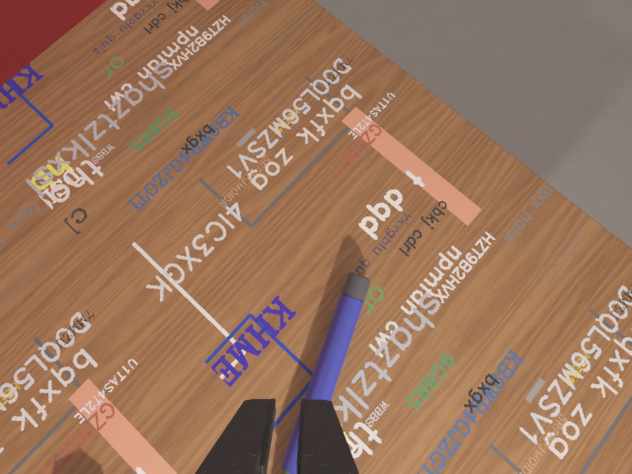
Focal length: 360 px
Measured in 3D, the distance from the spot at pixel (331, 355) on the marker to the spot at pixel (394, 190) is 115 mm.
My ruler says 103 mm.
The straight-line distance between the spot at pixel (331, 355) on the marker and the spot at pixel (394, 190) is 103 mm.
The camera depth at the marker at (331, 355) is 185 mm.
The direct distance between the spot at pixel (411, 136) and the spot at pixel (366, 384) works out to 150 mm.
